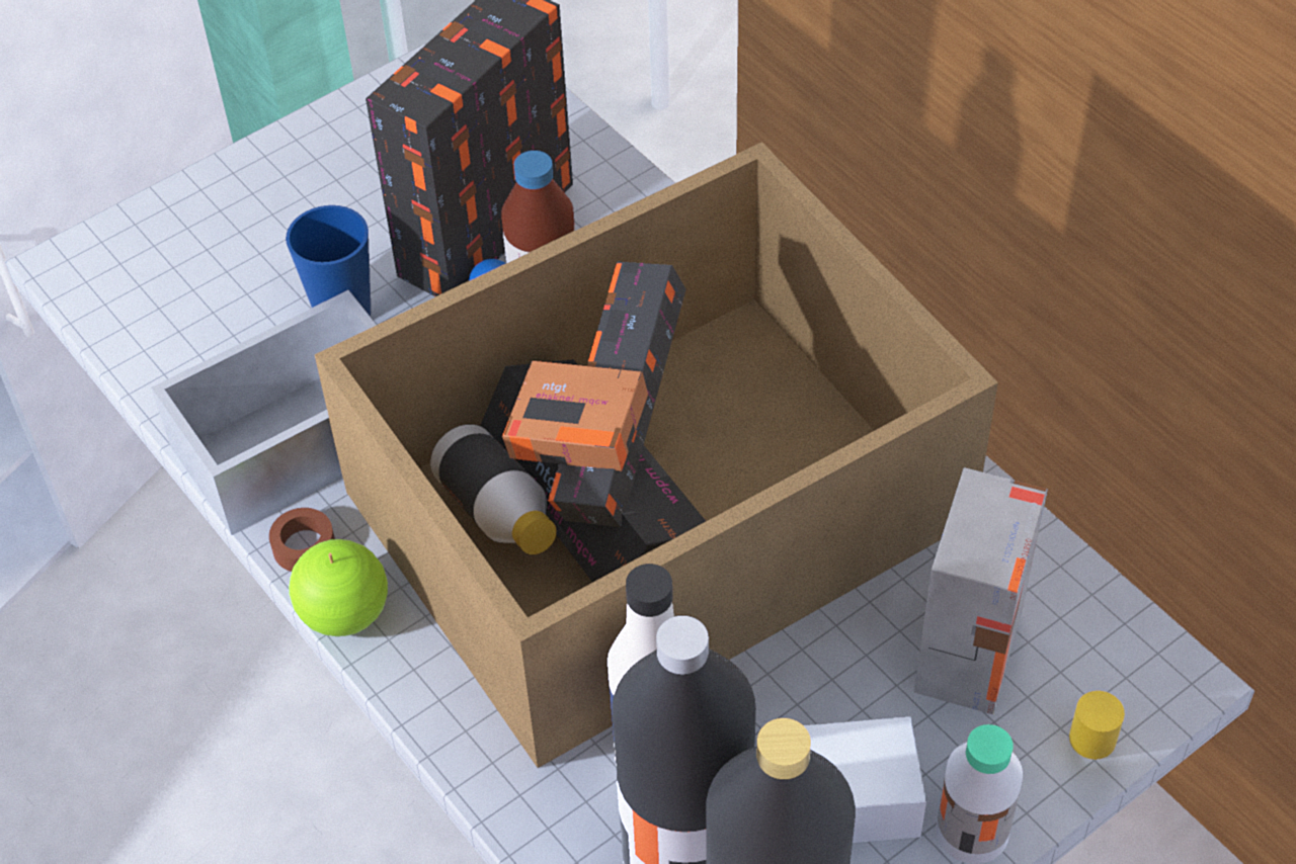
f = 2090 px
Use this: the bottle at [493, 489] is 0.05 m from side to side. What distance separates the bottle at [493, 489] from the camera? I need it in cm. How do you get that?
Actual span = 5.0 cm, as given
Edge pixels: (470, 516), (521, 467)
Span in pixels = √((521 - 470)² + (516 - 467)²) = 71 px
Distance = focal length · actual span / span in pixels = 2090 · 5.0 / 71 = 147.2 cm
